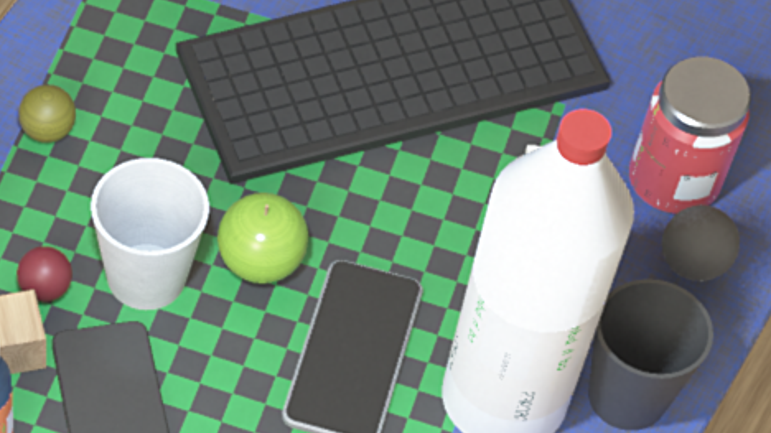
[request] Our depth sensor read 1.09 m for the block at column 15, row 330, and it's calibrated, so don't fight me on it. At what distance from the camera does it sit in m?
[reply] 1.09
